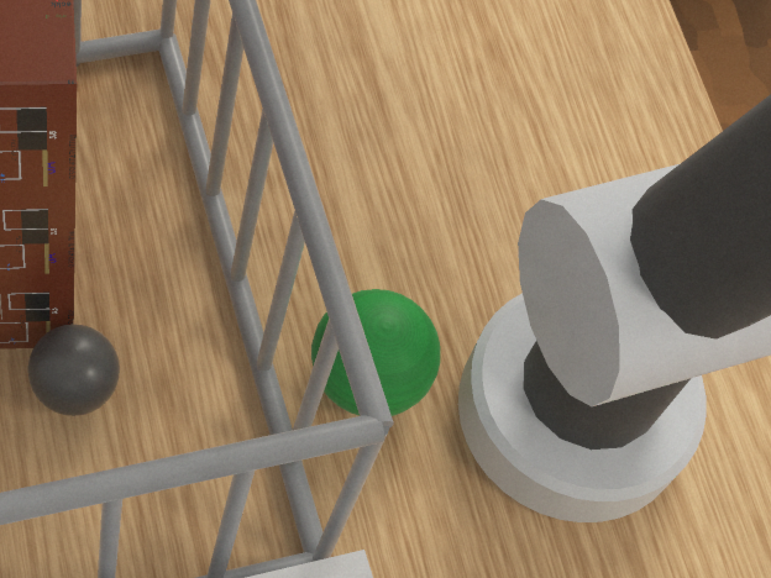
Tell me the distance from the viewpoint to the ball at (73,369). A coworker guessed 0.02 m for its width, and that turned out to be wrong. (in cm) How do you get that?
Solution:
Actual size ≈ 3.8 cm
Opposite edges: (29, 370), (119, 370)
Apparent size = 119 - 29 = 90 px
Focal length ≈ 1650 px
Distance from the camera = focal length · actual size / apparent size = 1650 · 3.8 / 90 = 69.7 cm
